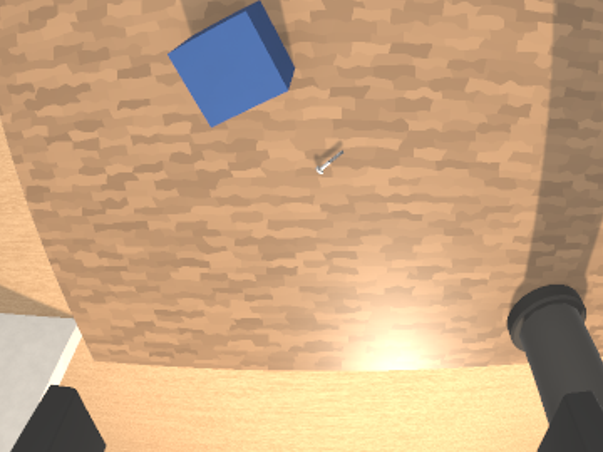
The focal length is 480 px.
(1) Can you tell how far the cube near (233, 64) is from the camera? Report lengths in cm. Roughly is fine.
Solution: That's 29 cm.
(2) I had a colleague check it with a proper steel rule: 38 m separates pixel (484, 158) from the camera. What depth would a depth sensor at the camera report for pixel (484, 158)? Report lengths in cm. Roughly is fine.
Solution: I think there's been a mix-up: it looks like 38 cm, not 38 m.
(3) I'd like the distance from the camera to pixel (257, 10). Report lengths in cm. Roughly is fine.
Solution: 30 cm, roughly.
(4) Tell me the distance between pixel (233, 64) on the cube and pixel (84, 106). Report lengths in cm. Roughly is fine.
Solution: The distance is about 16 cm.
